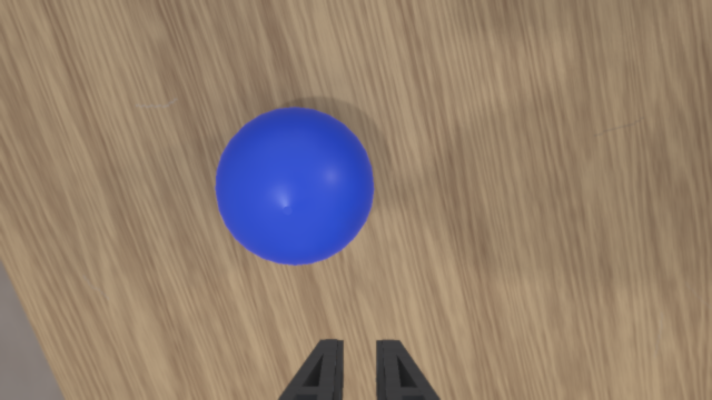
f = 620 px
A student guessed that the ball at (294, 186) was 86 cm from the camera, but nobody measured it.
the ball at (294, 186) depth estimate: 19.5 cm
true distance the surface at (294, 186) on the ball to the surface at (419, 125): 7.2 cm
